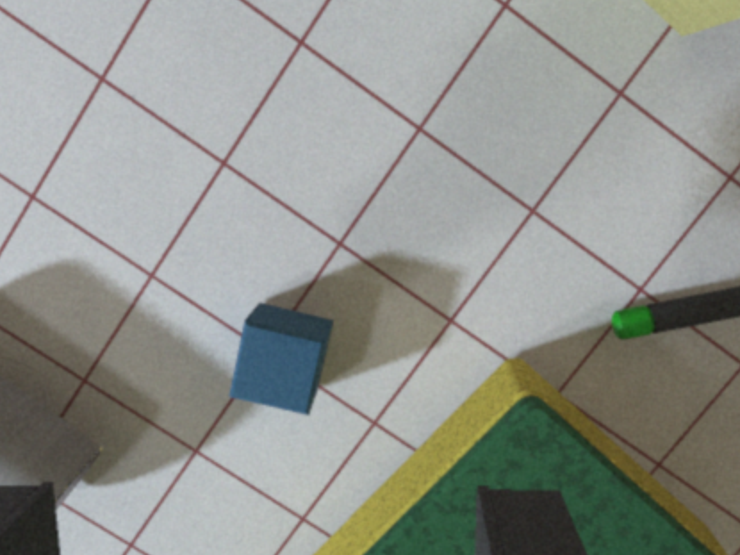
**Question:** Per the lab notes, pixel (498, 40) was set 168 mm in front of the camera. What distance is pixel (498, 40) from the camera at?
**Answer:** 168 mm

